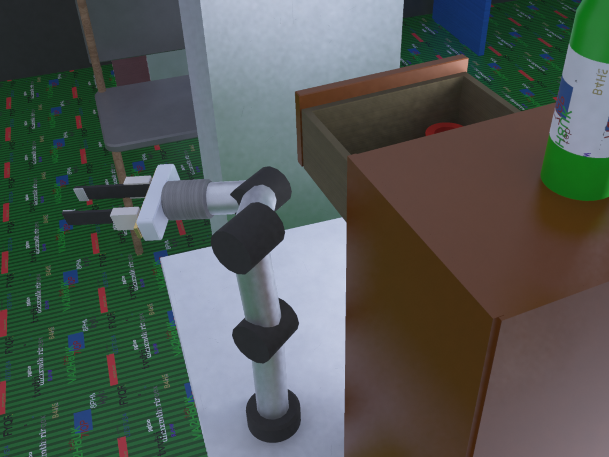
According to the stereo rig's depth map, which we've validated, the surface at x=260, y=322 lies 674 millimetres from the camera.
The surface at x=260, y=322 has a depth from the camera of 674 millimetres.
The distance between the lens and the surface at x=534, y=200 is 436 millimetres.
